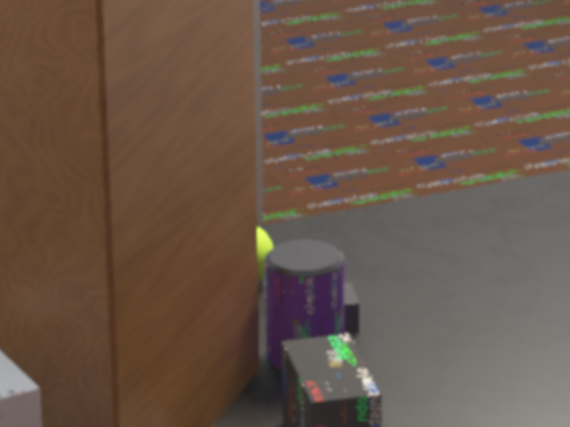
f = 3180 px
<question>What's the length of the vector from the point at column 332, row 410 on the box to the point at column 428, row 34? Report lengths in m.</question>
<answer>~2.88m</answer>
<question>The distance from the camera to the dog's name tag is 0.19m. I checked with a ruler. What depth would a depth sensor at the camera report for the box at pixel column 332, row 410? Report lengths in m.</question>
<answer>~2.77m</answer>
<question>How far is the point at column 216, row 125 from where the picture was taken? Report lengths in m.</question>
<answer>~2.79m</answer>
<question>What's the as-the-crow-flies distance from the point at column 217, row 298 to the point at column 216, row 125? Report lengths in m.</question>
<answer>~0.17m</answer>
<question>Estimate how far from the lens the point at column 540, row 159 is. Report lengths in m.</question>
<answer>~5.11m</answer>
